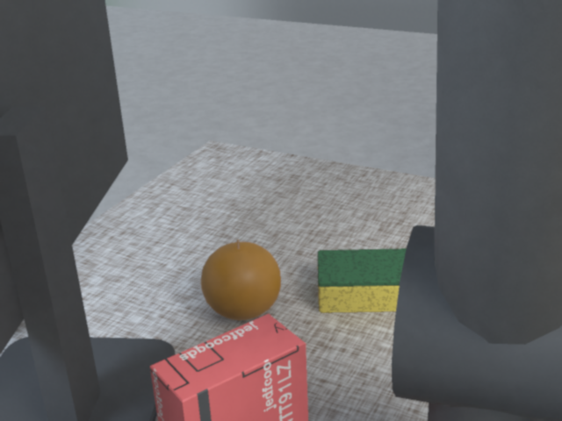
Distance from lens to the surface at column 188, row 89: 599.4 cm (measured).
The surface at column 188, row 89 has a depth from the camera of 599.4 cm.
